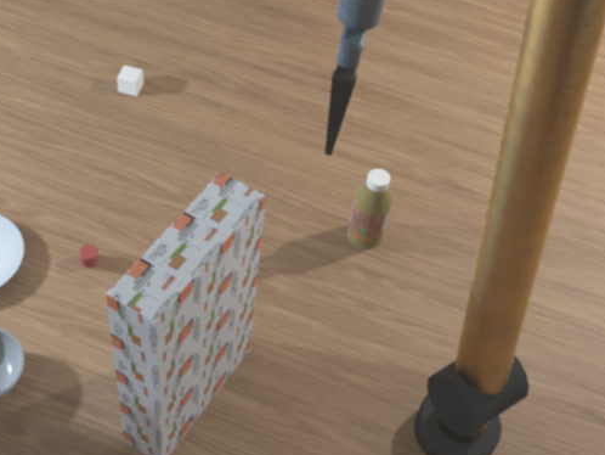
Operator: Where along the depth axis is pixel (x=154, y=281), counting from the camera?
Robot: 85.5 cm
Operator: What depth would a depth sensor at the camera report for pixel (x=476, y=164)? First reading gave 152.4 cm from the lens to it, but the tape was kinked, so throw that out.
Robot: 142.3 cm
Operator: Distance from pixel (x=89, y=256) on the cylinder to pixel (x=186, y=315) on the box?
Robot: 36.7 cm
